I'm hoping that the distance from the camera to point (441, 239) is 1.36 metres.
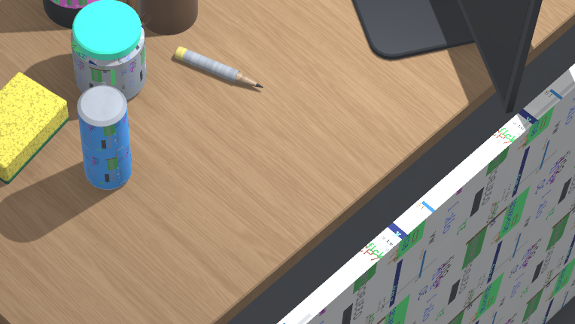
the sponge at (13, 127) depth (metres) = 1.86
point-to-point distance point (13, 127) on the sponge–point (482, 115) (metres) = 1.02
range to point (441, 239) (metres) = 1.8
